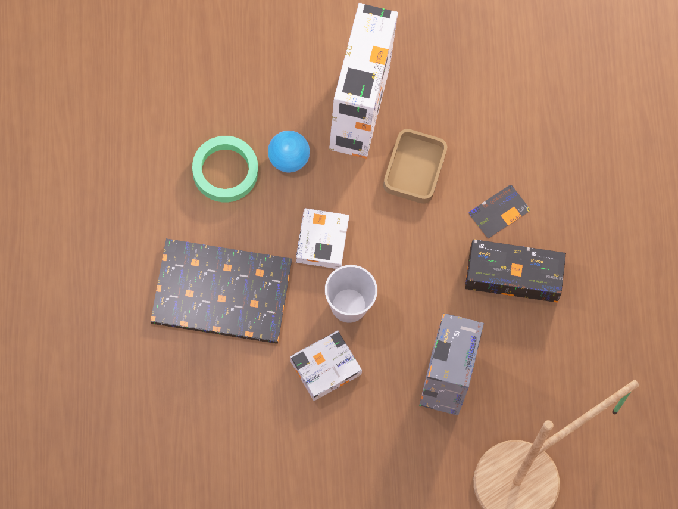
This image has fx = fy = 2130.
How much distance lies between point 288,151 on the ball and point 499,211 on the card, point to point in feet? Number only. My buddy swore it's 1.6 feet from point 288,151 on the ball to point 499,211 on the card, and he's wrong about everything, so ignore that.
1.2
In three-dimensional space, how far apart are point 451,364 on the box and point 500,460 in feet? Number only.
0.7
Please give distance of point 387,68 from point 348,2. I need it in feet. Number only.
0.6
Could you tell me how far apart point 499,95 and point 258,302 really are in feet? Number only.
1.7
